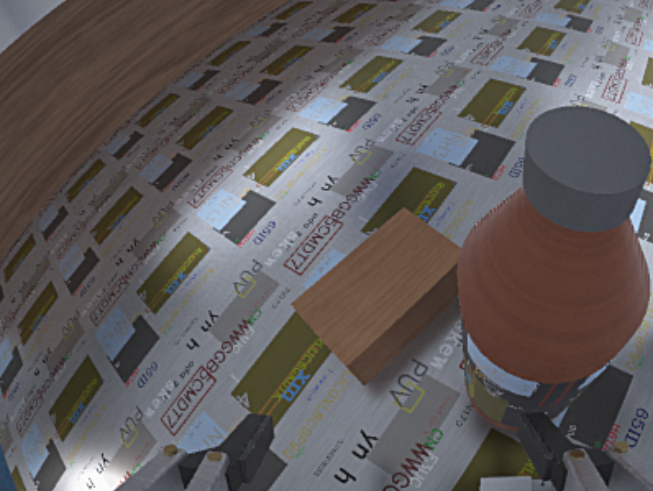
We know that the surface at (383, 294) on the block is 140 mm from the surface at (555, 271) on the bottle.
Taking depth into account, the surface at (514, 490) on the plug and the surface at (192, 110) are 544 mm apart.
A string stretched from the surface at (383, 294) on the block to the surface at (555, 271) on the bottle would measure 140 mm.
